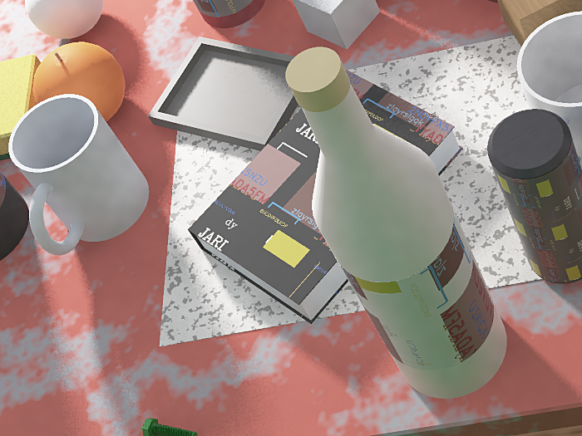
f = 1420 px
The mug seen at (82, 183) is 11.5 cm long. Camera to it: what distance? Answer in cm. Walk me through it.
Real size = 11.5 cm (your figure)
Edges: (51, 98), (101, 240)
Size in the image = sqrt((101 - 51)^2 + (240 - 98)^2) = 151 px
Depth = focal length * real size / size in the image = 1420 * 11.5 / 151 = 108.1 cm
